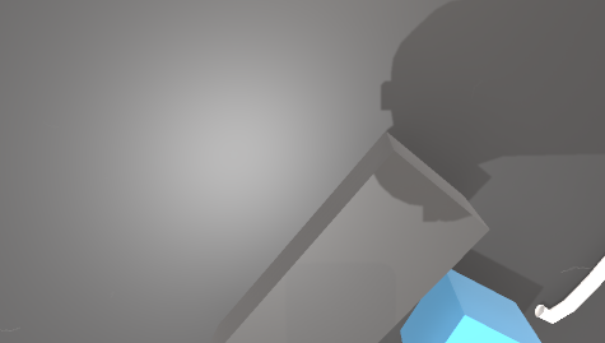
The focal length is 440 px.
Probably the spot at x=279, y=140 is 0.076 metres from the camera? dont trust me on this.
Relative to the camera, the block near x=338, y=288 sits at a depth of 0.14 metres.
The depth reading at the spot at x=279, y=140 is 0.163 metres.
